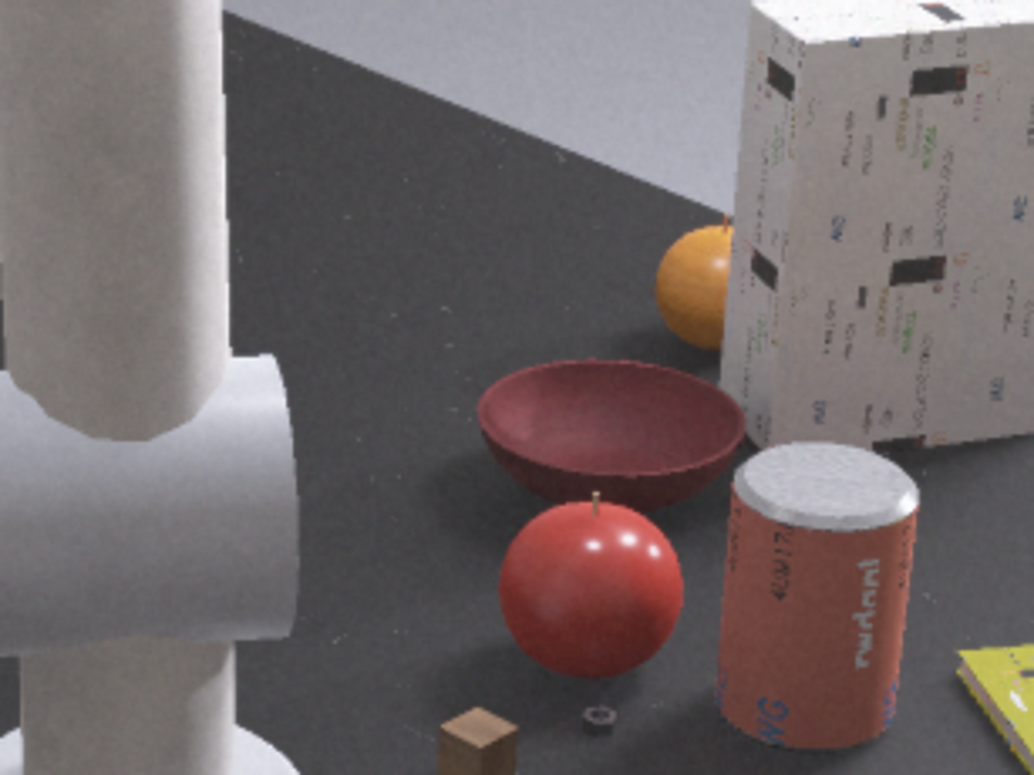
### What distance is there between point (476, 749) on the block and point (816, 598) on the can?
0.15 metres.

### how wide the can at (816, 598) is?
0.07 metres.

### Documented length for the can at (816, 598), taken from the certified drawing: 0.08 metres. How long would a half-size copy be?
0.04 metres.

